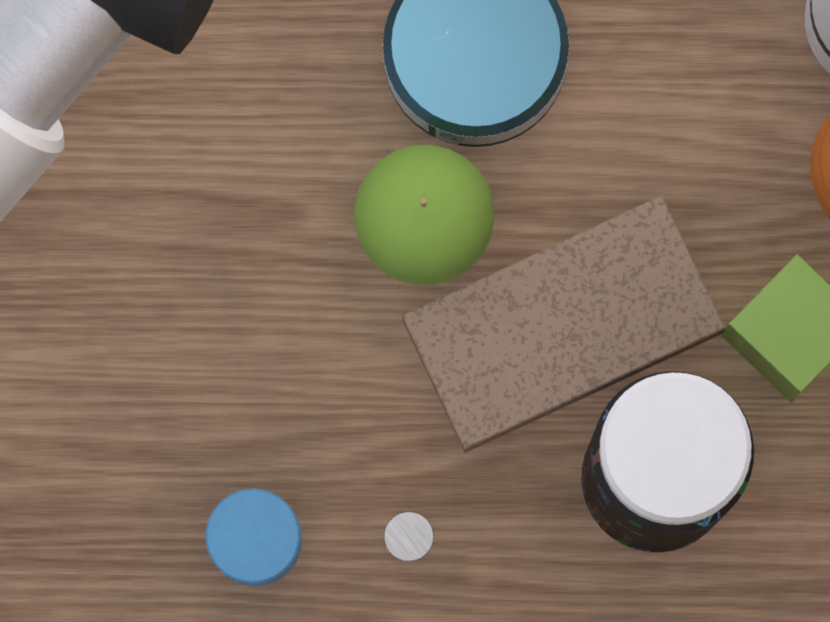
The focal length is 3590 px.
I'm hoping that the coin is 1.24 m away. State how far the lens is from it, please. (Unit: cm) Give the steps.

Physical span ≈ 2.2 cm
Edge pixels: (384, 536), (433, 536)
Span in pixels = 433 − 384 = 49 px
Distance = focal length × physical span / span in pixels = 3590 × 2.2 / 49 = 161.2 cm
